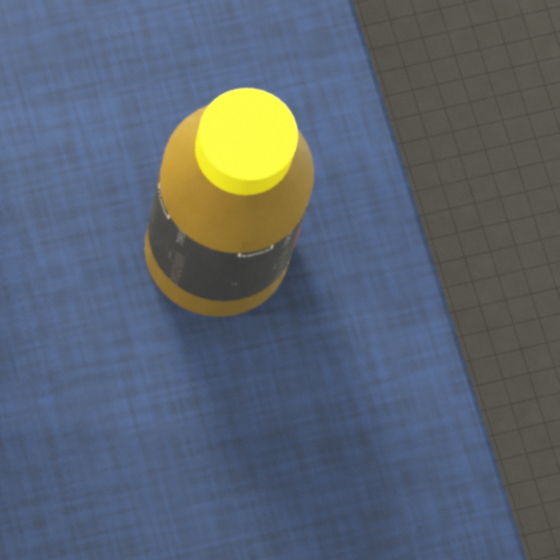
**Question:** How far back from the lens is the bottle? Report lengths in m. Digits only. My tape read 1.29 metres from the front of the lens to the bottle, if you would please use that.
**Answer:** 1.29

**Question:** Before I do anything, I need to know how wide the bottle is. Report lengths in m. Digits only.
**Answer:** 0.05

